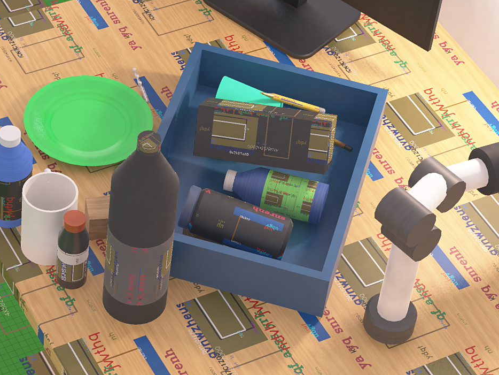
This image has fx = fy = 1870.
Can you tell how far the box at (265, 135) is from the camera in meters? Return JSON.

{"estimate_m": 2.65}

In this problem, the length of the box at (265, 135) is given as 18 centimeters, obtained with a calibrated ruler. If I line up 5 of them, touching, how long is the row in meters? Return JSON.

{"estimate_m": 0.9}

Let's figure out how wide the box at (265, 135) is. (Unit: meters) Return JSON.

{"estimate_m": 0.08}

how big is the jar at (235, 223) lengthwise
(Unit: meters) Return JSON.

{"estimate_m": 0.14}

